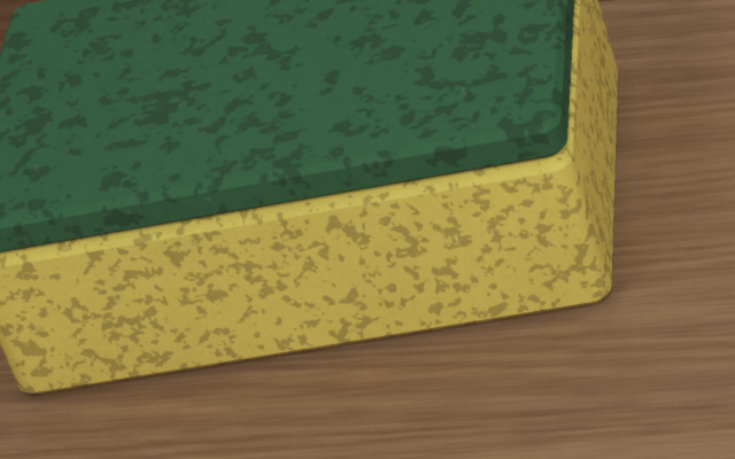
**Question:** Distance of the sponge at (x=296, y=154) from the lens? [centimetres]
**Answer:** About 48.9 centimeters.

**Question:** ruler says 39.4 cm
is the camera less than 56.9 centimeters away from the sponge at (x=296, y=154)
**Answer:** Yep.

